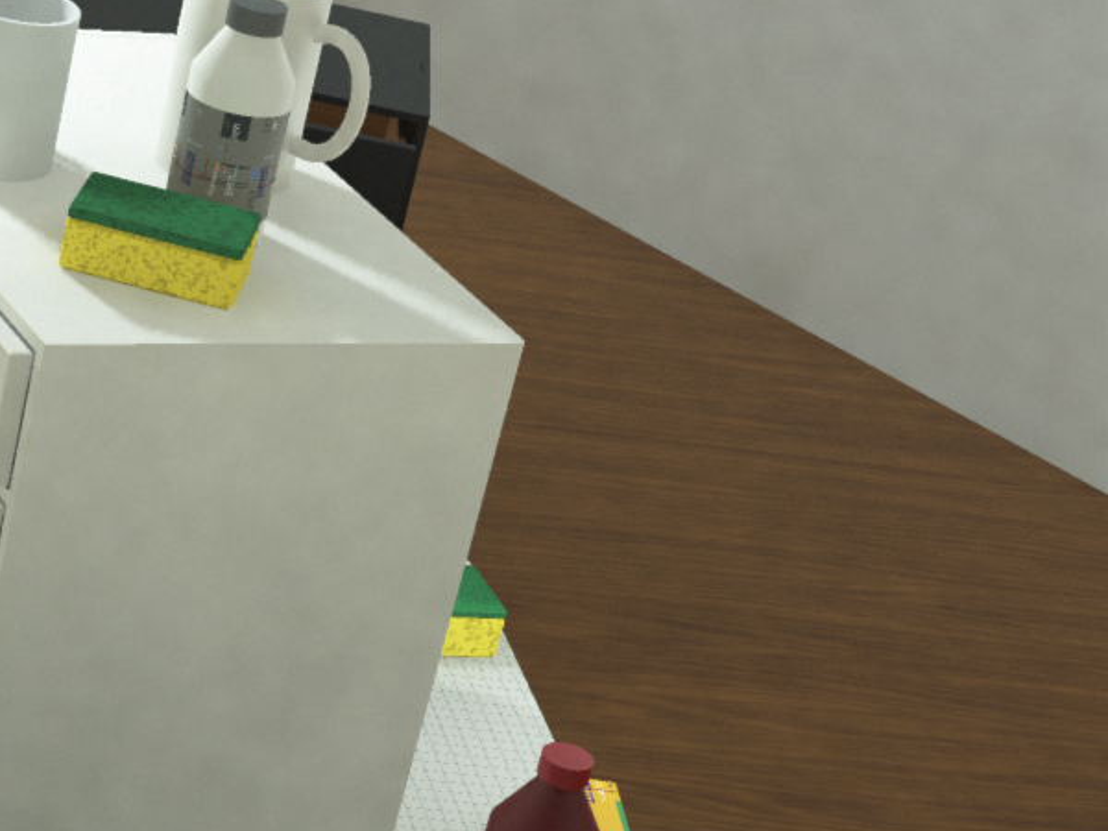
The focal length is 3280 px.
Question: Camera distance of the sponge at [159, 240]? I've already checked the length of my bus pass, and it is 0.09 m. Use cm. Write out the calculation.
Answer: True span ~ 9.2 cm
Edge pixels: (68, 217), (249, 263)
Apparent span = sqrt((249 - 68)**2 + (263 - 217)**2) = 187 px
Distance = focal length * true span / apparent span = 3280 * 9.2 / 187 = 161.4 cm
